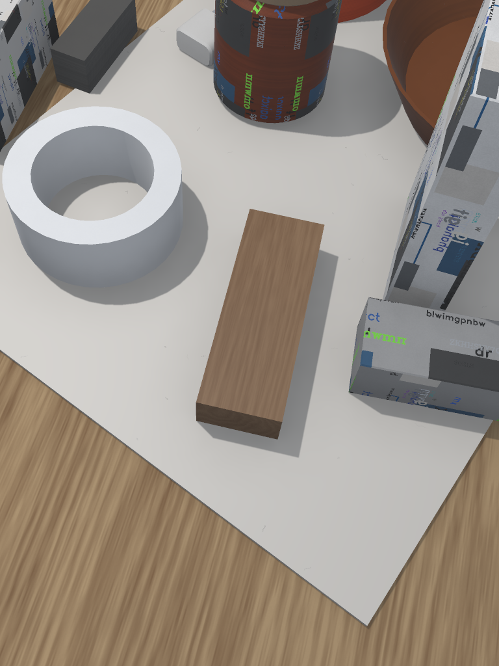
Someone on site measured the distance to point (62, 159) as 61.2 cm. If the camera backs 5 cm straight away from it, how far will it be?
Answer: Going by the figure you gave, it's 66.2 cm.
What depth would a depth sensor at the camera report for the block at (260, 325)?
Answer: Measured from the camera, the block at (260, 325) is 54.8 cm away.
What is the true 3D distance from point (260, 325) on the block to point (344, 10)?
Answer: As the crow flies, point (260, 325) on the block to point (344, 10) is 37.9 cm.
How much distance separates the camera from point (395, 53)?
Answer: The depth at point (395, 53) is 69.3 cm.
